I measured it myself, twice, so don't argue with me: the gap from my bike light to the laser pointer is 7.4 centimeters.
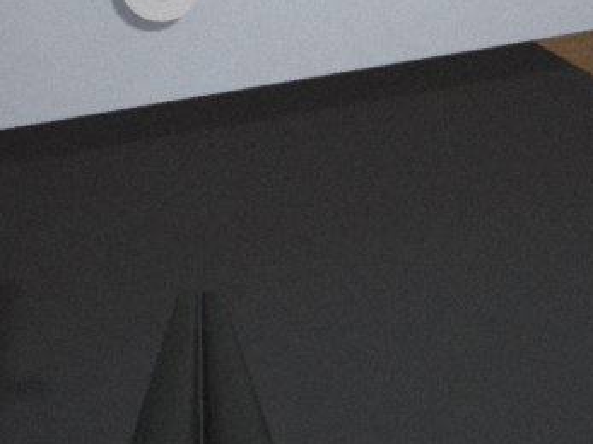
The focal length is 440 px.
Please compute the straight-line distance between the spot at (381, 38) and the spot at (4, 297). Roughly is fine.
I'd say 54 centimeters.

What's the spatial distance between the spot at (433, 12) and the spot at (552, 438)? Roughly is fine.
Around 40 centimeters.

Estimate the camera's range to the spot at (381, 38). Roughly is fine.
44 centimeters, roughly.

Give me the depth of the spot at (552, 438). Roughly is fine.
I'd say 47 centimeters.

